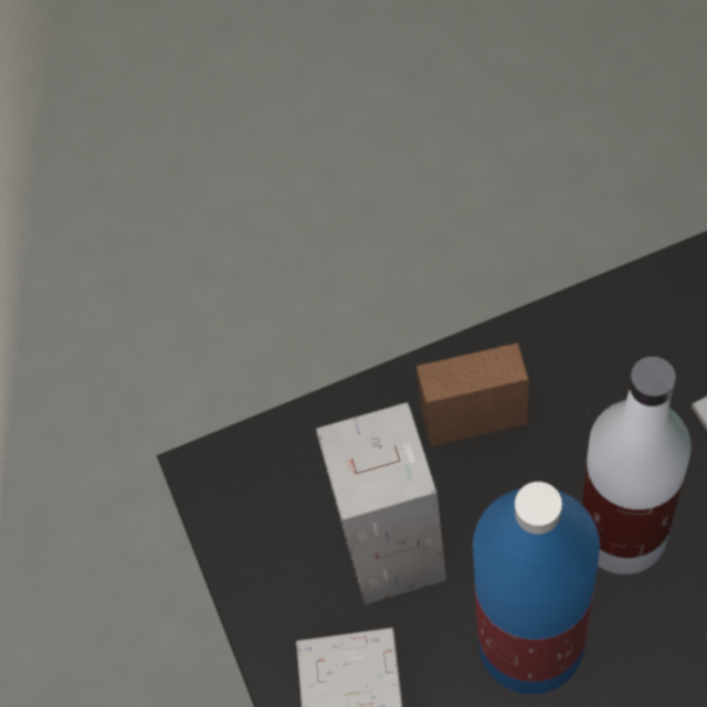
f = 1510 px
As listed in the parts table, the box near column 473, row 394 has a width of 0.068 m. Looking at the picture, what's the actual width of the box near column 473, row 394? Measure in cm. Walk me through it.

Real size ~ 6.8 cm (your figure)
So the width is 6.8 cm.
